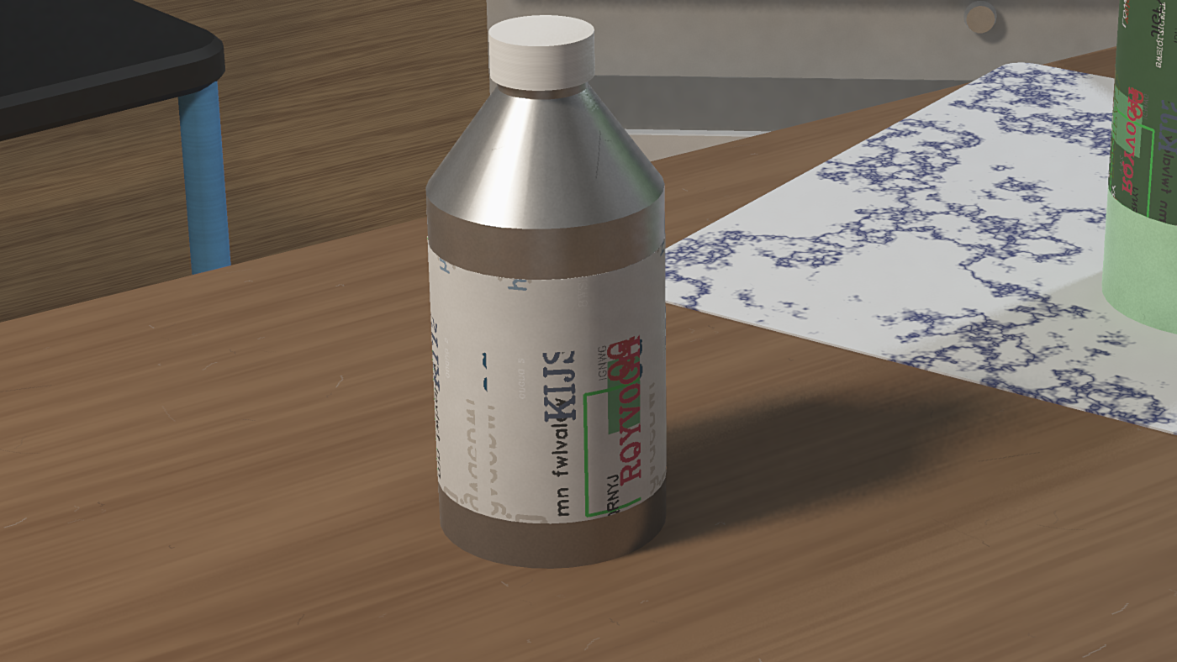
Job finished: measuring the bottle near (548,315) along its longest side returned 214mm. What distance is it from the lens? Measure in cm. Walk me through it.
True size ≈ 21.4 cm, as given
Edges: (543, 15), (549, 568)
Size in the image = √((549 - 543)² + (568 - 15)²) = 553 px
Focal length ≈ 2730 px
Depth = focal length × true size / size in the image = 2730 × 21.4 / 553 = 105.6 cm
